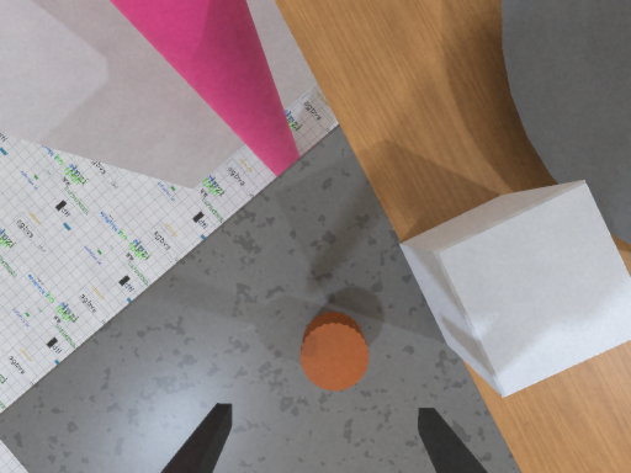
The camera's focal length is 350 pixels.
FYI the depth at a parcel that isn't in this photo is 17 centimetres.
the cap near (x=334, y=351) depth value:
17 centimetres
